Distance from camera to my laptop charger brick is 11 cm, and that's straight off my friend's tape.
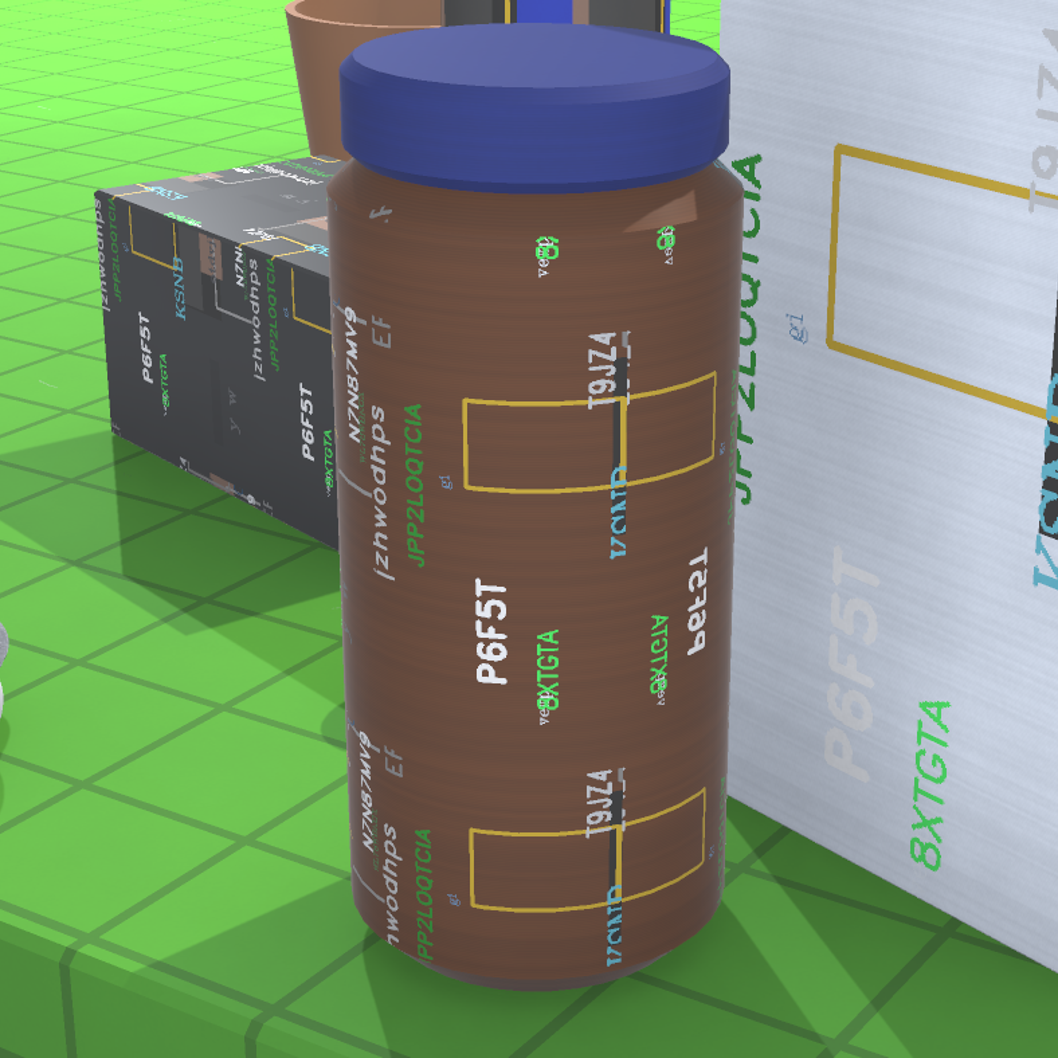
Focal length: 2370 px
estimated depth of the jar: 34 cm
